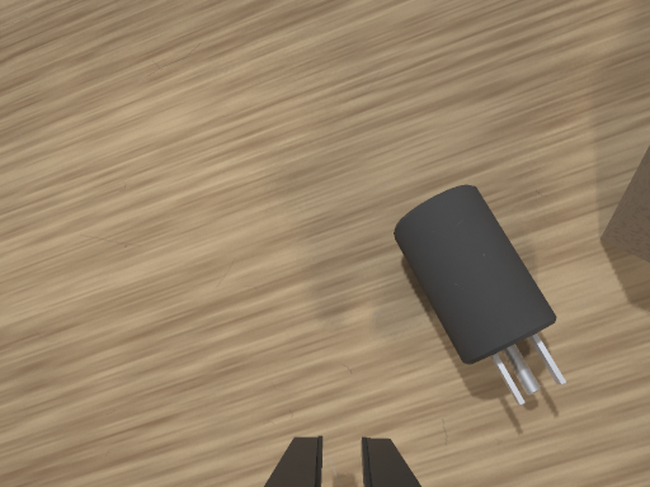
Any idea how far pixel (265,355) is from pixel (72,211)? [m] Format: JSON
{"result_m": 0.104}
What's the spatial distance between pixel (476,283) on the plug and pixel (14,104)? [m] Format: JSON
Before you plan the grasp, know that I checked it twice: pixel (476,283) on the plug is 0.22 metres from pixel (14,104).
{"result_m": 0.22}
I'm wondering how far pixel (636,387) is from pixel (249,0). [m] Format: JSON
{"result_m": 0.211}
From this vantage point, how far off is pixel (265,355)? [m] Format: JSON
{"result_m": 0.196}
